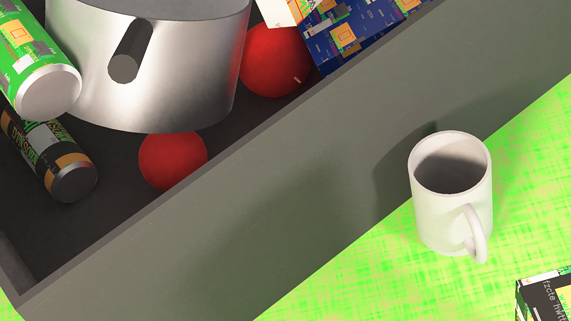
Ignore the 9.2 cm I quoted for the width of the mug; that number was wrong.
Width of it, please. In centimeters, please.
6.8

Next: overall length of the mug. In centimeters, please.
11.9

